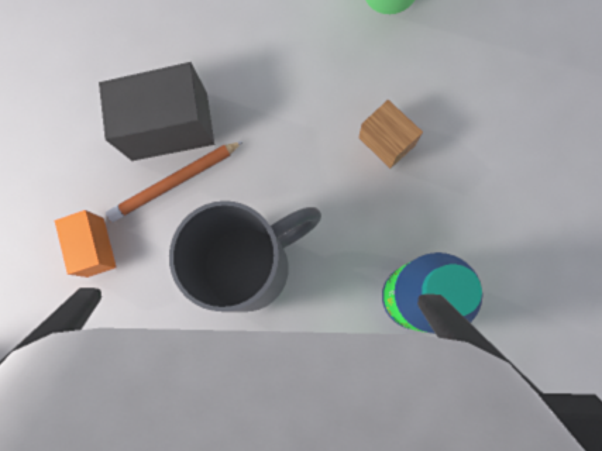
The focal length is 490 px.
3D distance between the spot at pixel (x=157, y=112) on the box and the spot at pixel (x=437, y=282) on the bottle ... 243 millimetres.
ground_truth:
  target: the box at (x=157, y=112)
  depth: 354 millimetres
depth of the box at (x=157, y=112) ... 354 millimetres.
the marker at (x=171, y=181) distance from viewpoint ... 390 millimetres.
